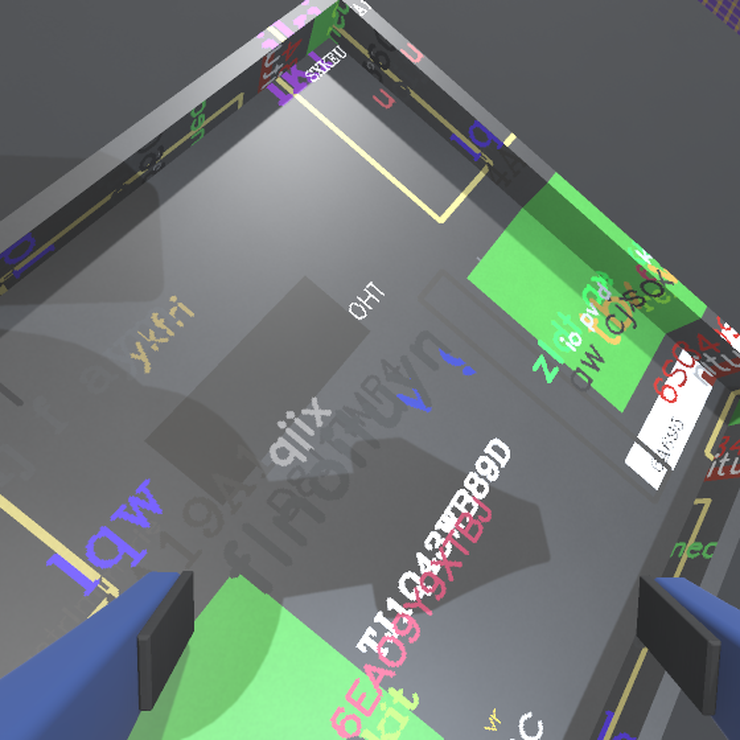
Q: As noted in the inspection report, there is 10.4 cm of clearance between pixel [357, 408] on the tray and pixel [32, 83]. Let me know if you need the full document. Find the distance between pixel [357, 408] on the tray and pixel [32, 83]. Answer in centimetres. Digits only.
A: 10.4
